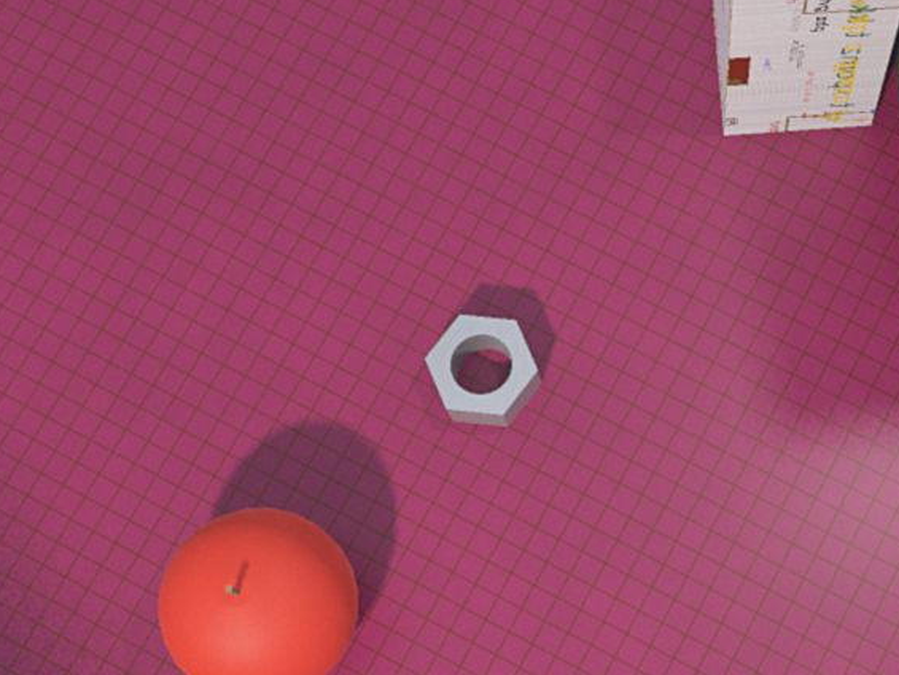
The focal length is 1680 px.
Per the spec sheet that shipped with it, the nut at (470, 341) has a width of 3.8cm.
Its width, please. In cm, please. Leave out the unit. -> 3.8
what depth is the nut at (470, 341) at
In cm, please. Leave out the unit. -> 67
